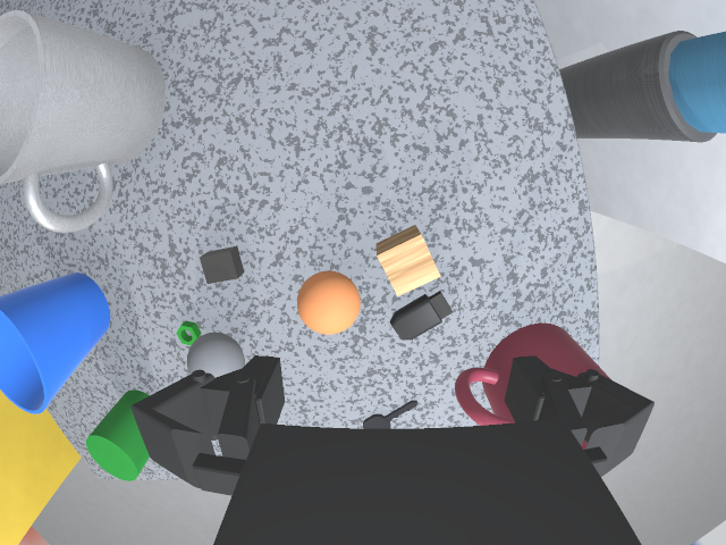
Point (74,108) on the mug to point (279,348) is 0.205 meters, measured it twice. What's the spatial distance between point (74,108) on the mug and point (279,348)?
0.205 meters
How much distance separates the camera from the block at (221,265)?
0.226 meters
